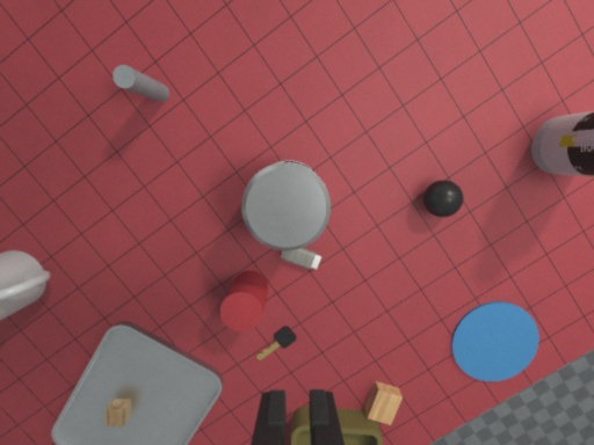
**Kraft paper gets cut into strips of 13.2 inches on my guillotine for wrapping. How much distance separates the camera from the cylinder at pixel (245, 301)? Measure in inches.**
Approximately 14 inches.

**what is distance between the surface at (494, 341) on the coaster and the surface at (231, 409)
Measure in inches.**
Approximately 13.2 inches.

